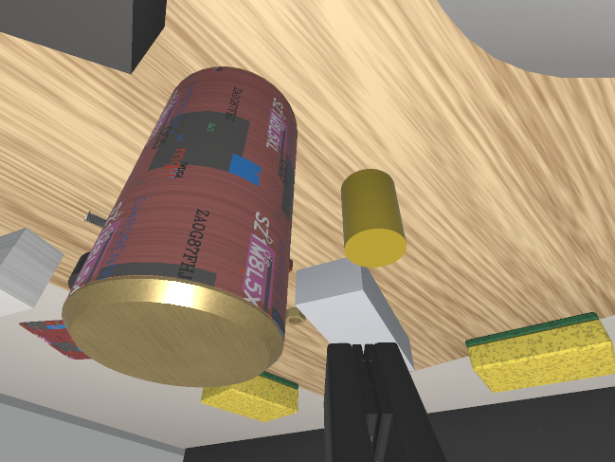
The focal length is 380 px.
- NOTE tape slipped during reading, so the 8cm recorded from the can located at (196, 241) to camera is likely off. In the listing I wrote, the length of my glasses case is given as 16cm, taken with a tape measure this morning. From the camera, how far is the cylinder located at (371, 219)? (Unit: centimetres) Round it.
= 19
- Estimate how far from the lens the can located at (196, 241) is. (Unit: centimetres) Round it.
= 10
